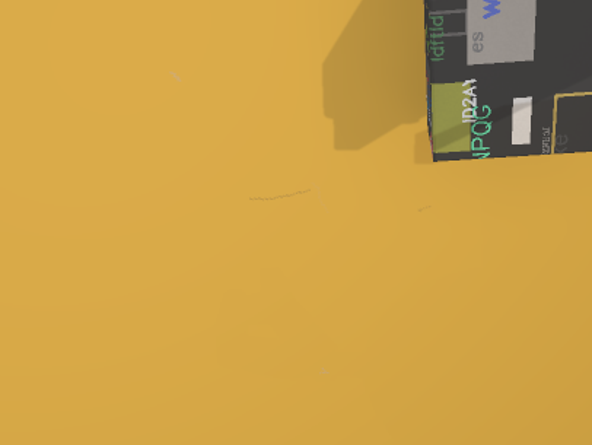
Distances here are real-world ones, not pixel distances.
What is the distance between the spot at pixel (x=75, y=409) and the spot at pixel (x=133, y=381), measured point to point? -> 1.2 inches
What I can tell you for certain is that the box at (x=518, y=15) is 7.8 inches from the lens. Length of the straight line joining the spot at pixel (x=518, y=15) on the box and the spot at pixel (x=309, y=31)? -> 2.5 inches
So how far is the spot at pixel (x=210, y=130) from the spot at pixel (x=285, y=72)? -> 1.3 inches
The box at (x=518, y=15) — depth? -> 7.8 inches
